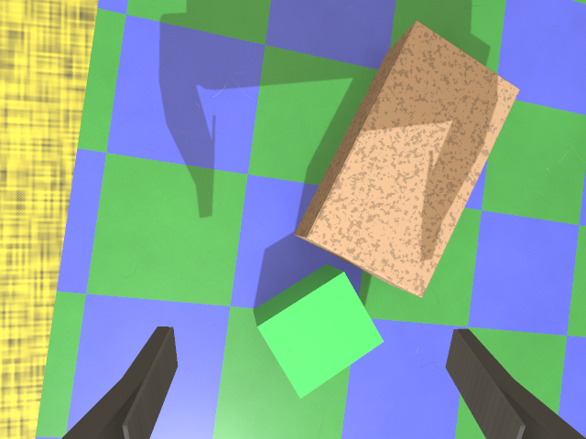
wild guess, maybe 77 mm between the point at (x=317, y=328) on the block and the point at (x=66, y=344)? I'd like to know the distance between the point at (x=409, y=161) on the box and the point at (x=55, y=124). The point at (x=409, y=161) on the box and the point at (x=55, y=124) are 148 mm apart.
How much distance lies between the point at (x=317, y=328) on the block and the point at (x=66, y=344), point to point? The segment joining the point at (x=317, y=328) on the block and the point at (x=66, y=344) has a length of 104 mm.
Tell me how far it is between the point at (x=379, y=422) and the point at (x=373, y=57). The point at (x=379, y=422) and the point at (x=373, y=57) are 177 mm apart.
